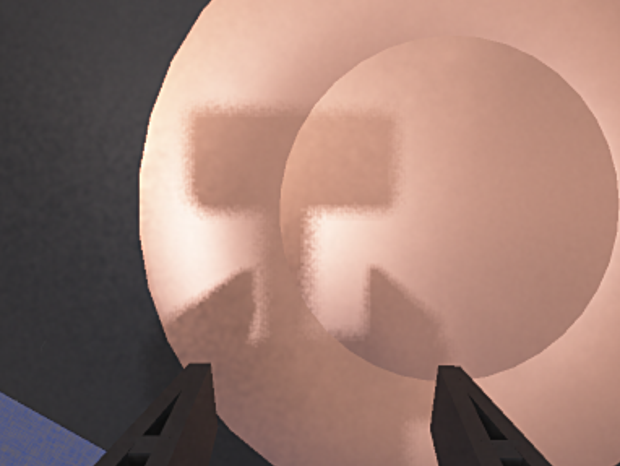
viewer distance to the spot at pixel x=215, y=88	0.179 m
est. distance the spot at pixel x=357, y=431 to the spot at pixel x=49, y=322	0.143 m
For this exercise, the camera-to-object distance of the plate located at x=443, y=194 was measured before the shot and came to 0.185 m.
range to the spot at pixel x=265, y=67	0.172 m
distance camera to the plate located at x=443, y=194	0.185 m
